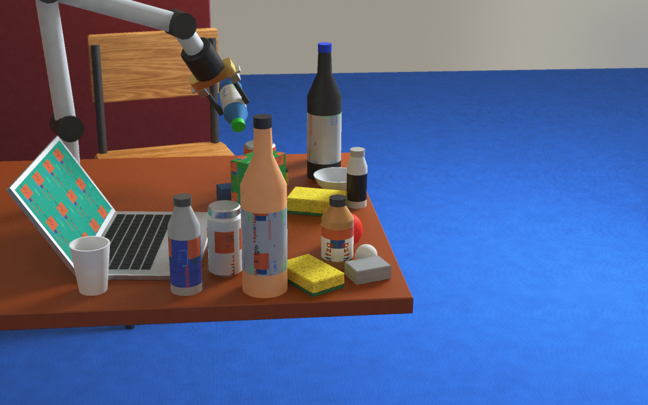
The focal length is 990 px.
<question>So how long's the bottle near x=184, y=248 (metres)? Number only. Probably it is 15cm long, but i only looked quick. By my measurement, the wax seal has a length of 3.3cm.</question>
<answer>0.17</answer>
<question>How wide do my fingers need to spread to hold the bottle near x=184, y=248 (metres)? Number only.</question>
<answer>0.05</answer>
